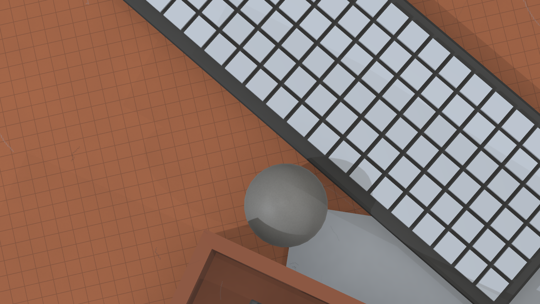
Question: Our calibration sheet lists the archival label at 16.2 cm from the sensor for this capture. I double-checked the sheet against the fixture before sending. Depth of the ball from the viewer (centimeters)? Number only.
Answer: 86.1

